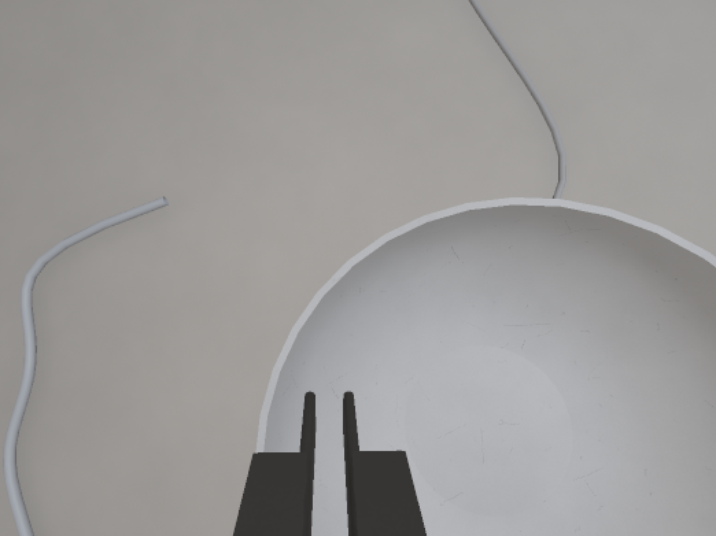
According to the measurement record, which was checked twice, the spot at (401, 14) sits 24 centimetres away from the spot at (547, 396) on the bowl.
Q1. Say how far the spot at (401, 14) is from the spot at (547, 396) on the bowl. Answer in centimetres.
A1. 24 centimetres

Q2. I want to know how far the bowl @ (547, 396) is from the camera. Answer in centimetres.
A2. 17.9 centimetres

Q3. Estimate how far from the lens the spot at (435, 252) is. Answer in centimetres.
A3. 16.2 centimetres

